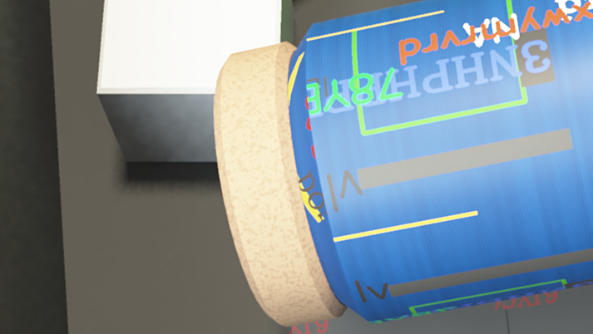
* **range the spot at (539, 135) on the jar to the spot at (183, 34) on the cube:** 0.18 meters
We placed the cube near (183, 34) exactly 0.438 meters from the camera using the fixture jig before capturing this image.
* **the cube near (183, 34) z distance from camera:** 0.438 meters
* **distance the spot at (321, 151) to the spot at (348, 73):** 0.016 meters
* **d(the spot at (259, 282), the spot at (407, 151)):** 0.041 meters
